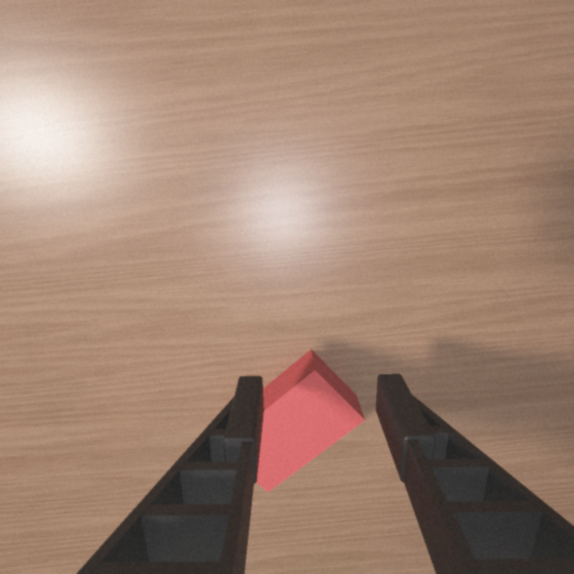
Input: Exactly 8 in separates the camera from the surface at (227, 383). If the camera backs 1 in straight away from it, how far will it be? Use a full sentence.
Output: Going by the figure you gave, it's 9 in.
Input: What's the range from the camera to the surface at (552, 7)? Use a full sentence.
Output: The distance between the lens and the surface at (552, 7) is 6 in.
